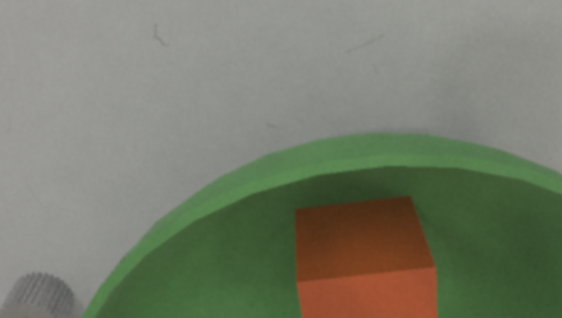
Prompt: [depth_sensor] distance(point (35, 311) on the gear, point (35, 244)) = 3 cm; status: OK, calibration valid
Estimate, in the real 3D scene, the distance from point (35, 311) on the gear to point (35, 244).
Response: 3 cm, going by the figure you gave.

